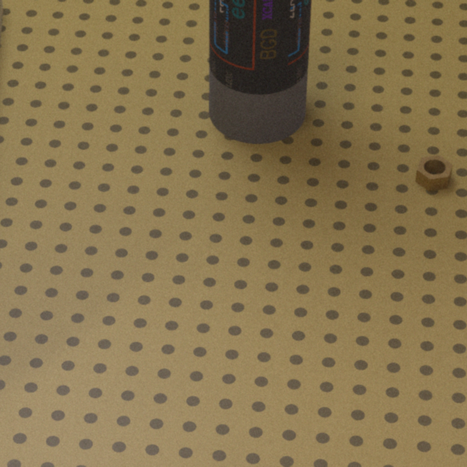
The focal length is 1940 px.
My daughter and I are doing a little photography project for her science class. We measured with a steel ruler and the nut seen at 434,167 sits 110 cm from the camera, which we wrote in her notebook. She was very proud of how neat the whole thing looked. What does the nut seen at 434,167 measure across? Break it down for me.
Distance from the camera = 110.0 cm (from the question)
Edges: (416, 171), (451, 175)
Apparent size = √((451 - 416)² + (175 - 171)²) = 35 px
Actual size = distance from the camera × apparent size / focal length = 110.0 × 35 / 1940 = 2.0 cm
